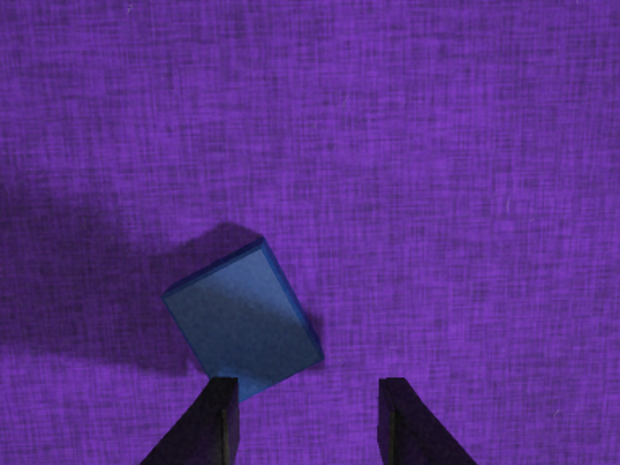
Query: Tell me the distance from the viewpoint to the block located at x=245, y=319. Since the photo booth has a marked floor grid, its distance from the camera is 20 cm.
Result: 20 cm
